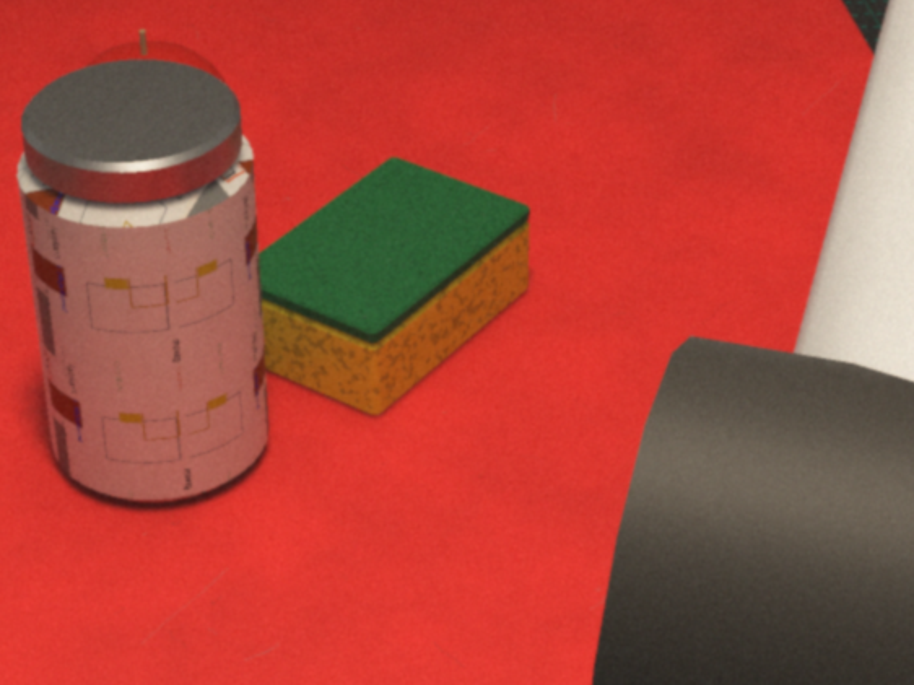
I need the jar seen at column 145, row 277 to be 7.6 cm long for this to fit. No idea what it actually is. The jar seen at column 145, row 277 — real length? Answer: around 14.6 cm
